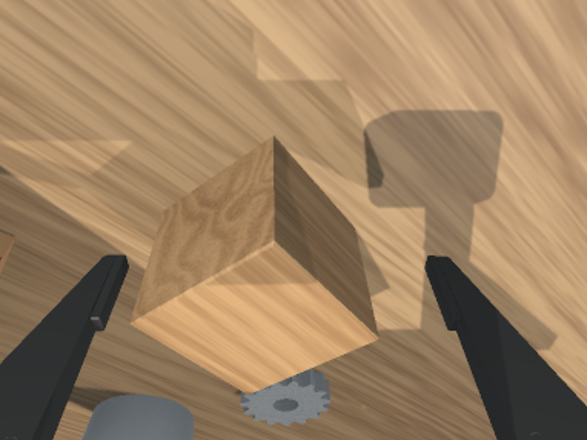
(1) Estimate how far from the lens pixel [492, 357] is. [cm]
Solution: 9.4 cm
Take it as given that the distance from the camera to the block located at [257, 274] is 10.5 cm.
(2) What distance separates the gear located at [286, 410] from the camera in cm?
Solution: 23.1 cm
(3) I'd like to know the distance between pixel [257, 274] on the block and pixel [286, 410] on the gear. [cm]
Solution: 15.2 cm
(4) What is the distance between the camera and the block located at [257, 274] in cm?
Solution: 10.5 cm
